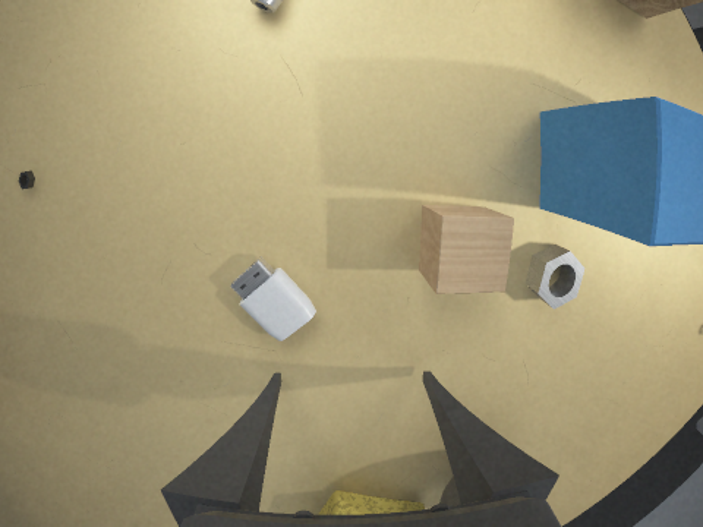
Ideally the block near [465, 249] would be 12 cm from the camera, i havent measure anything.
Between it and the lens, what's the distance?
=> 12.1 cm
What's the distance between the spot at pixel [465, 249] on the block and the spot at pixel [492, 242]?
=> 1.1 cm
